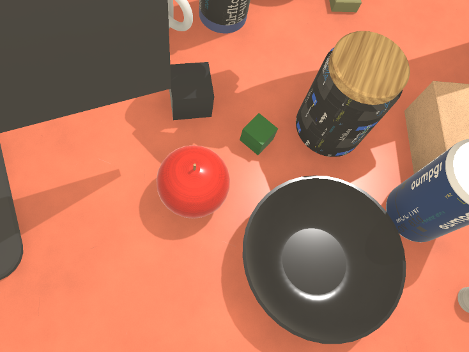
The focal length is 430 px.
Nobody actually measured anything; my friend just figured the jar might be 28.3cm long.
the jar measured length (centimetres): 13.6
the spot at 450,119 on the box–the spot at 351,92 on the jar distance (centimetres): 14
